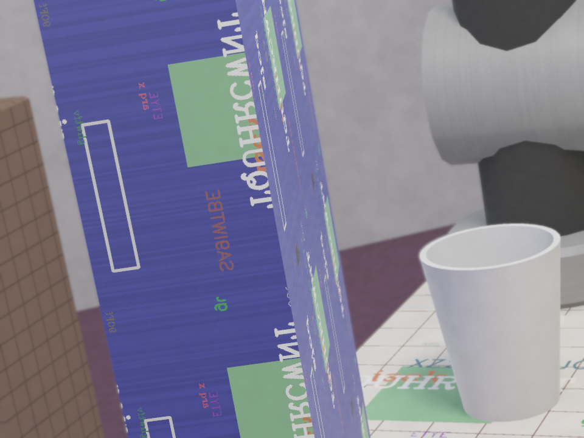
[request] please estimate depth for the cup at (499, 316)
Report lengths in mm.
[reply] 695
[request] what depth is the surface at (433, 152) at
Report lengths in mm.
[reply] 3438
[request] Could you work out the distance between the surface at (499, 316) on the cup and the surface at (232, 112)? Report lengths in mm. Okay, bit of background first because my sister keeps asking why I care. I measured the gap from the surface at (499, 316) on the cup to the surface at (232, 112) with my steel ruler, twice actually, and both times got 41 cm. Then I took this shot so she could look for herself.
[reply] 410
